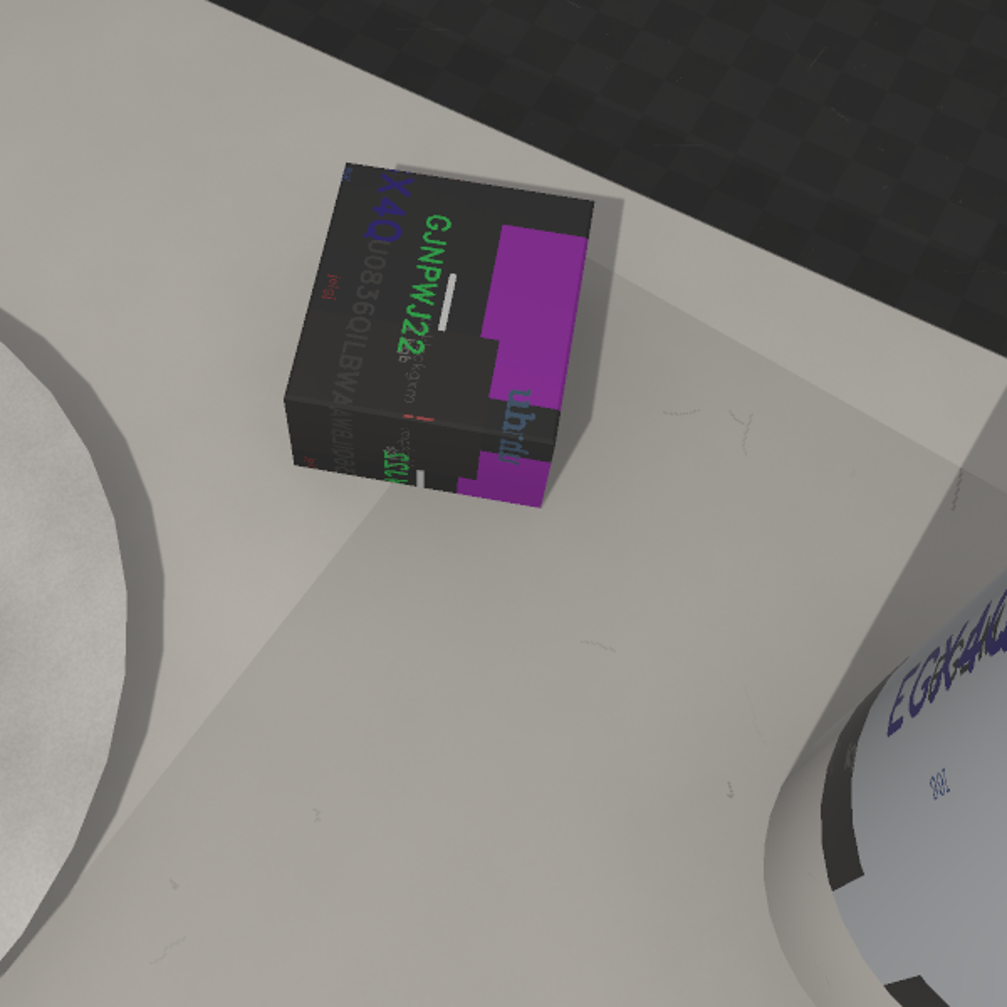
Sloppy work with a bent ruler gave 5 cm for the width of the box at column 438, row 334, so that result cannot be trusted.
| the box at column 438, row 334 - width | 6 cm |
